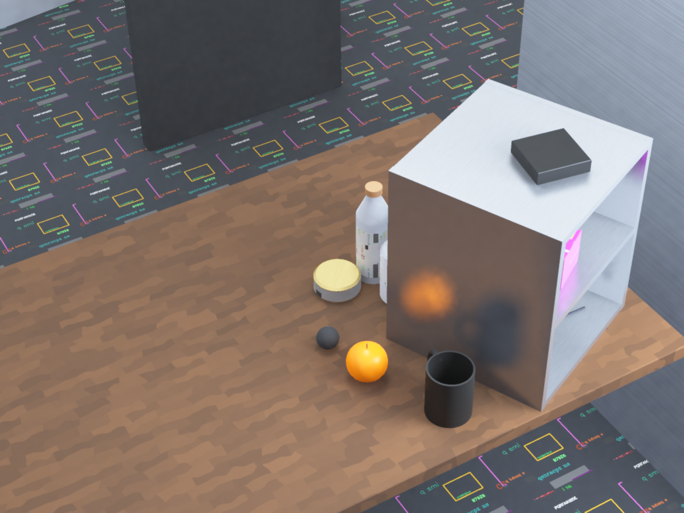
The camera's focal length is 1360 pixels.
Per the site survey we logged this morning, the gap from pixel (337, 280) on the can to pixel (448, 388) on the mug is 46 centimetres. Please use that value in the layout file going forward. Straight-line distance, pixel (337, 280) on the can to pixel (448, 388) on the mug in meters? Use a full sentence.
The 3D distance between pixel (337, 280) on the can and pixel (448, 388) on the mug comes to 0.46 metres.
